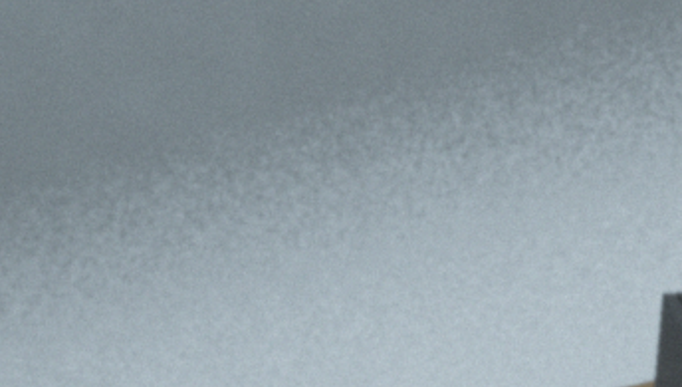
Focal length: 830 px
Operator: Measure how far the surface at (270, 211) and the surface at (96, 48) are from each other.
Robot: around 0.108 m
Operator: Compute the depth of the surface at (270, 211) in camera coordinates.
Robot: around 0.404 m
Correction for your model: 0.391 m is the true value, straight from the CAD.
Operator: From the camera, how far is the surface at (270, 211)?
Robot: 0.391 m
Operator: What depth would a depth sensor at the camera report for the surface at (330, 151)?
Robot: around 0.379 m
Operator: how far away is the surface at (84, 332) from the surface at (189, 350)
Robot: around 0.052 m
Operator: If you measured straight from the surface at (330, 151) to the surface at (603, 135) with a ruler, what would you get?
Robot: around 0.124 m
